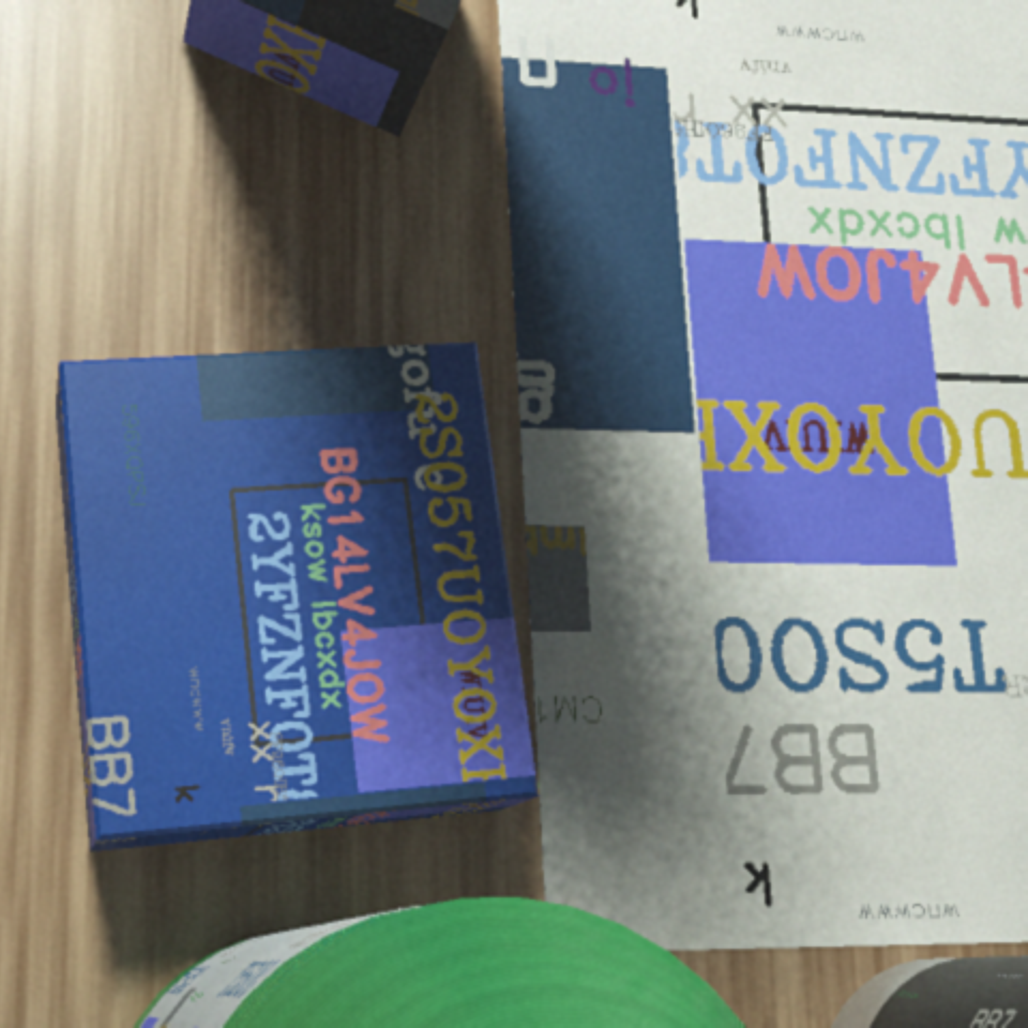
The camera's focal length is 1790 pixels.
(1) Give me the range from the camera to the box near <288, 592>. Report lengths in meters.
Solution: 0.295 m
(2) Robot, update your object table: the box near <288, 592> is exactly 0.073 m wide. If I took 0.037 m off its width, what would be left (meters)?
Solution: 0.036 m
